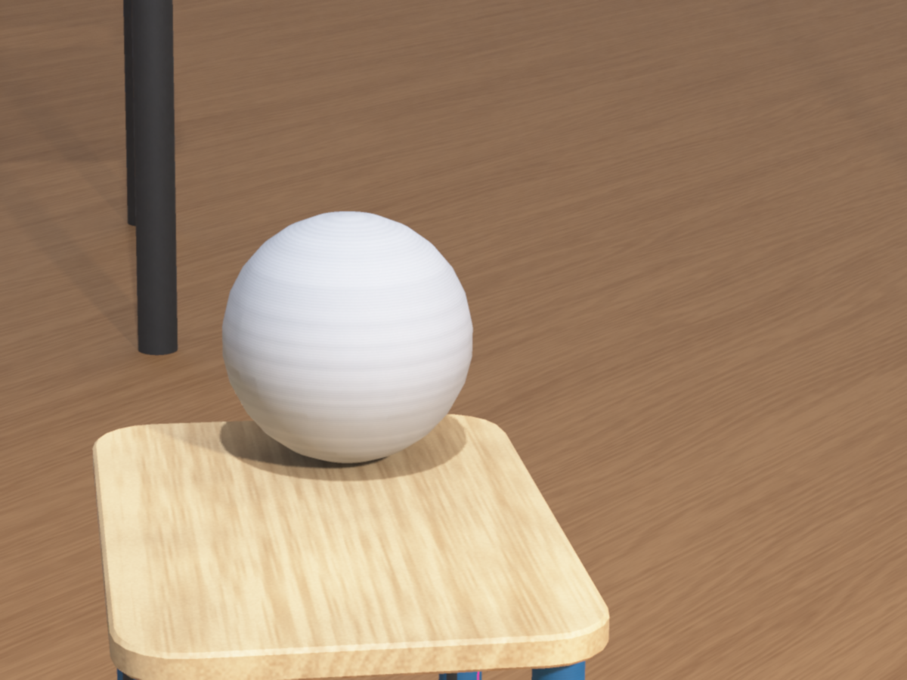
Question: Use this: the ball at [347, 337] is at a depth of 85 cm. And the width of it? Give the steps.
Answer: Depth = 85.0 cm (your figure)
Endpoints: (222, 337), (472, 337)
Span in the image = 472 - 222 = 250 px
Focal length ≈ 2540 px
Real span = depth · span in the image / focal length = 85.0 · 250 / 2540 = 8.4 cm
